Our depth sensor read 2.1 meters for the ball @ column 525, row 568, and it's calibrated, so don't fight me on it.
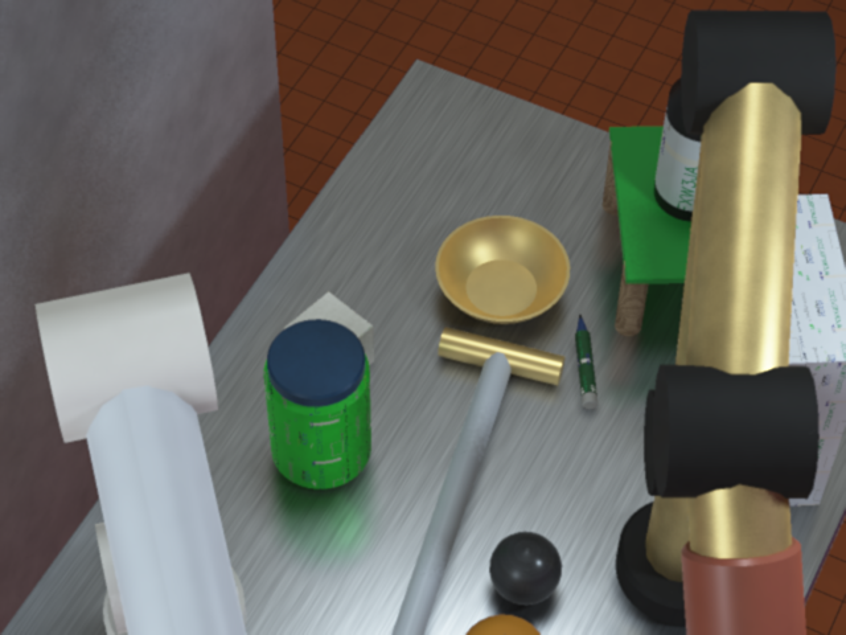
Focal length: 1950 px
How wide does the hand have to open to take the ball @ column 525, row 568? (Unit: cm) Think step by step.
Distance: about 210.0 cm (from the question)
Edge pixels: (489, 568), (561, 568)
Apparent size = 561 - 489 = 72 px
True size = distance * apparent size / focal length = 210.0 * 72 / 1950 = 7.8 cm
